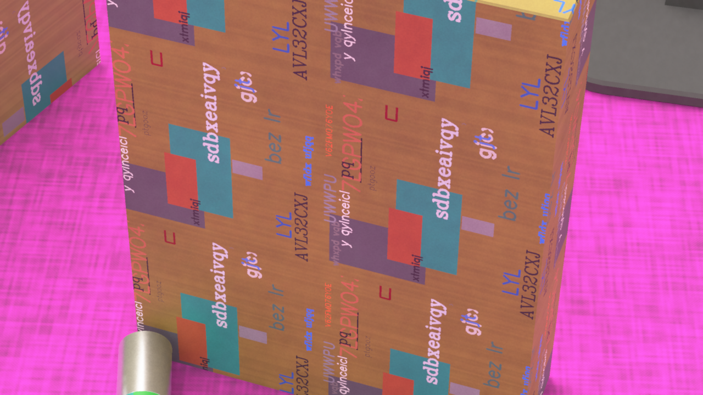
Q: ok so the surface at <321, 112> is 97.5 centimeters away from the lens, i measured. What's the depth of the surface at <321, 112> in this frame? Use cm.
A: The distance between the lens and the surface at <321, 112> is 97.5 centimeters.
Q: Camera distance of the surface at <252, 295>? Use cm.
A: In camera coordinates, the surface at <252, 295> has a depth of 108.7 centimeters.
